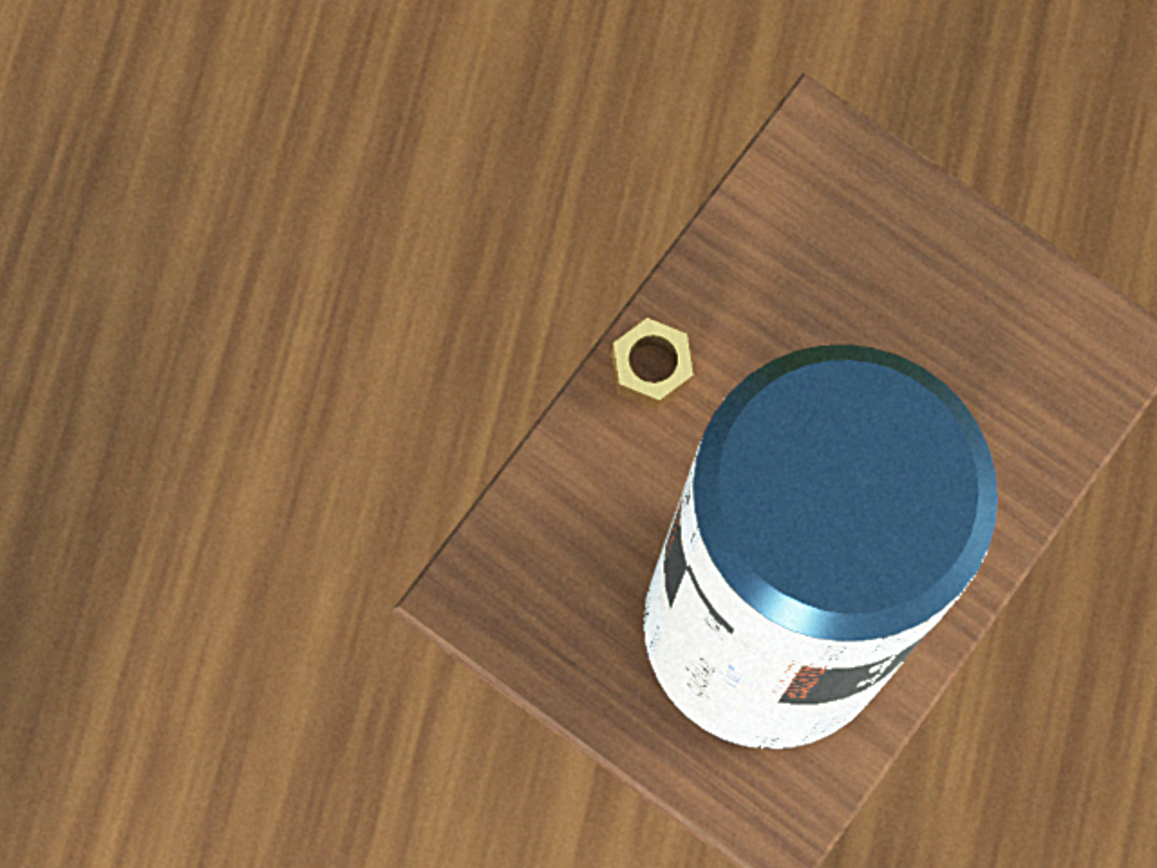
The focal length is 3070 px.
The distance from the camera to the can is 526 millimetres.
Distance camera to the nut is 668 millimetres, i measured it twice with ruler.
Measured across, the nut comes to 16 millimetres.
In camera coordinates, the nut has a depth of 668 millimetres.
